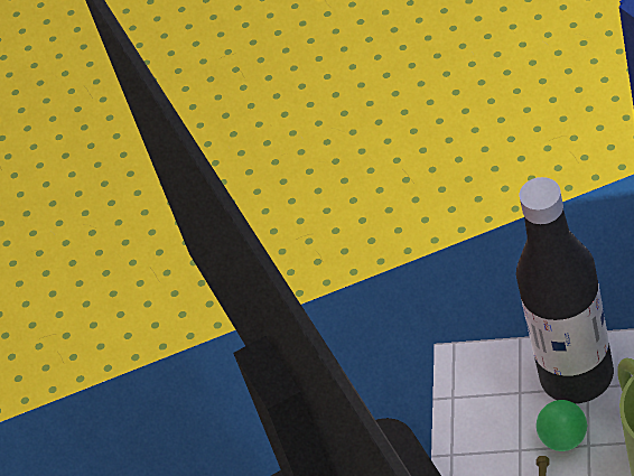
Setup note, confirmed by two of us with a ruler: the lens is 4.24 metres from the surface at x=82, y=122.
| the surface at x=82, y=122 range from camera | 4.24 metres |
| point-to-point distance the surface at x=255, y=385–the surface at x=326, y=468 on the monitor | 0.13 metres |
